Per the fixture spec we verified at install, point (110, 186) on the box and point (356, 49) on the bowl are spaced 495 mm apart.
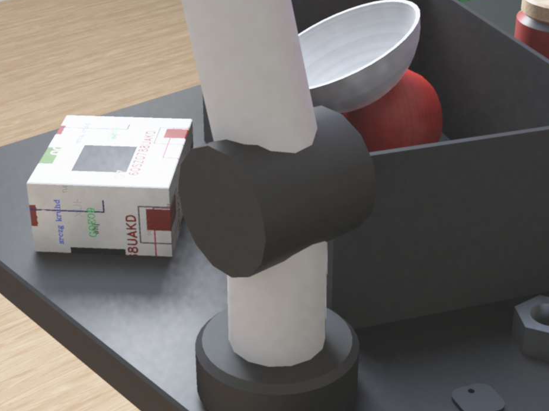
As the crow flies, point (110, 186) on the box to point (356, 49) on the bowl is 495 mm.
